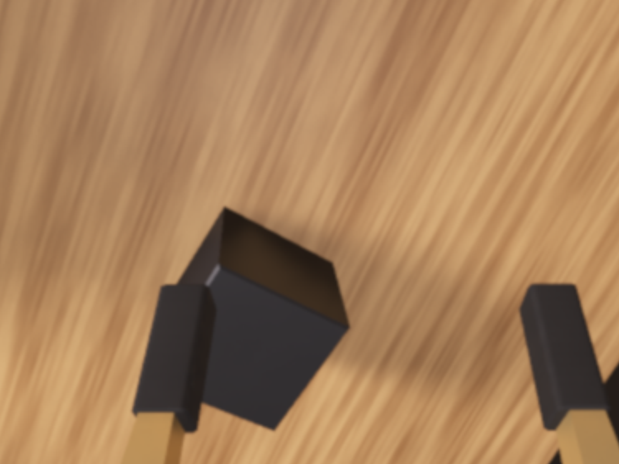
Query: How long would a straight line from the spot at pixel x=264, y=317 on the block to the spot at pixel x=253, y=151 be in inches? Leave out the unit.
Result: 2.4
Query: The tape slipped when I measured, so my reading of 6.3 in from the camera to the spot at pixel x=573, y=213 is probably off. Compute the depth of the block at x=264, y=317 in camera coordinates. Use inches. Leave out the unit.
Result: 7.3
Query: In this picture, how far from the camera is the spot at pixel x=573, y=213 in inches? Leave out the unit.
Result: 9.2
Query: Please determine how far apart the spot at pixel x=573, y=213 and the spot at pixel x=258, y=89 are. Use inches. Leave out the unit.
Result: 5.1
